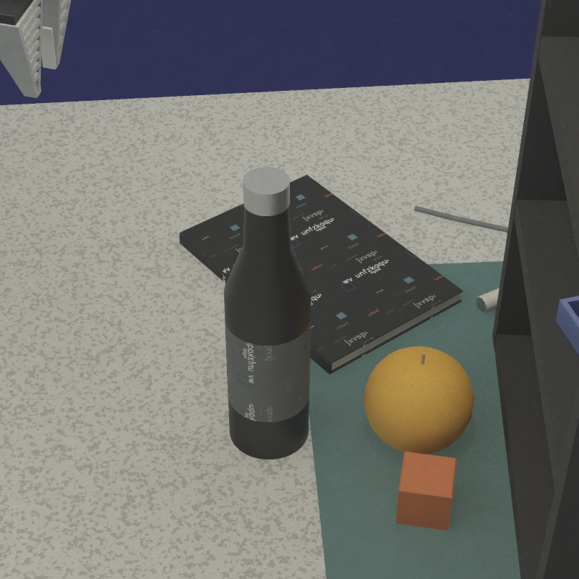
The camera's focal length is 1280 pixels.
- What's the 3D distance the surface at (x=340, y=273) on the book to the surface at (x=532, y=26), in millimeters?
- Just about 2159 millimeters.
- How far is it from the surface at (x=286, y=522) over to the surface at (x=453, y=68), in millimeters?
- Roughly 2180 millimeters.
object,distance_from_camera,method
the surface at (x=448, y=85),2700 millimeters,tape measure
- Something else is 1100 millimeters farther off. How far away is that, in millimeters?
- That would be 3800 millimeters.
